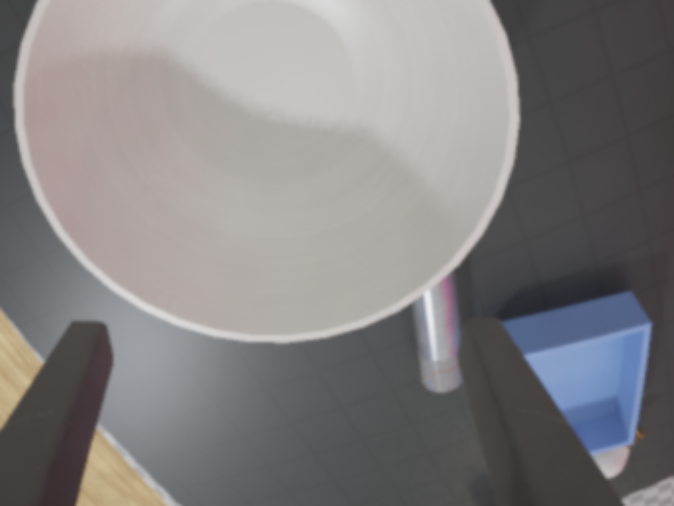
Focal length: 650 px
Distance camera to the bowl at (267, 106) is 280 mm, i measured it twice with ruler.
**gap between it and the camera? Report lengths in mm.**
280 millimetres

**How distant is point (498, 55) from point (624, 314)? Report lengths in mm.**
roughly 197 millimetres

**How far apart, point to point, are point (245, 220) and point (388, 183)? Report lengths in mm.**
roughly 68 millimetres

